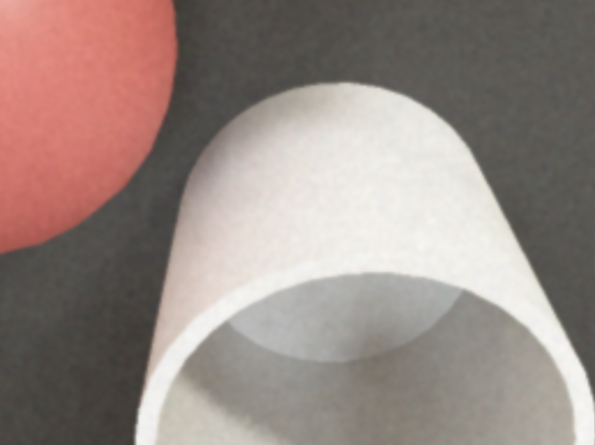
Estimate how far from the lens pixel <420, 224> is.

14.7 centimeters

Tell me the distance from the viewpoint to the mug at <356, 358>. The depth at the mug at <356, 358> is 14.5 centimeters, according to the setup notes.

14.5 centimeters

